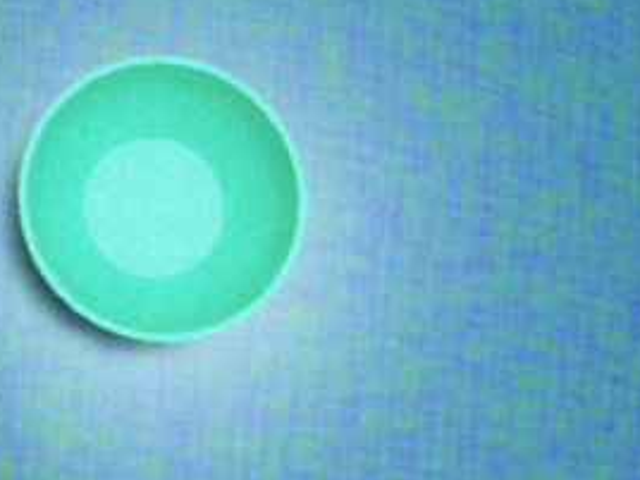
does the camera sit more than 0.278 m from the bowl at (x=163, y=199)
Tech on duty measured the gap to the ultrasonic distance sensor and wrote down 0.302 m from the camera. Yes.
